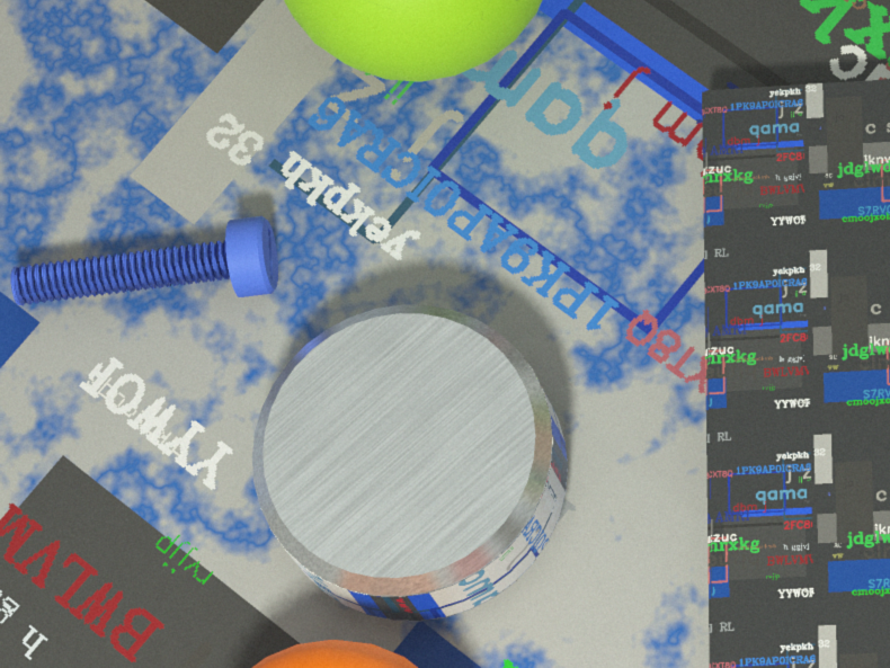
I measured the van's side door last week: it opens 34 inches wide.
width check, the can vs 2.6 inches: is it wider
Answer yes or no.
yes
